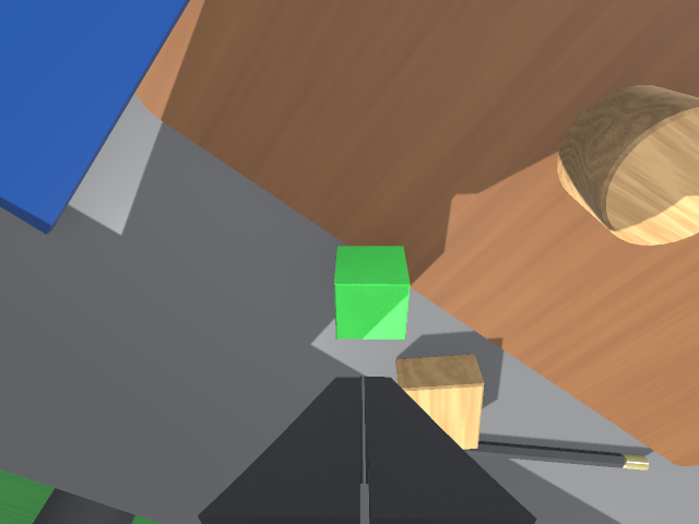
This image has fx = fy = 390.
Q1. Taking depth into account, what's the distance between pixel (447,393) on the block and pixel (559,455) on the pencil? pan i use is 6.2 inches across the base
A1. 3.9 inches.

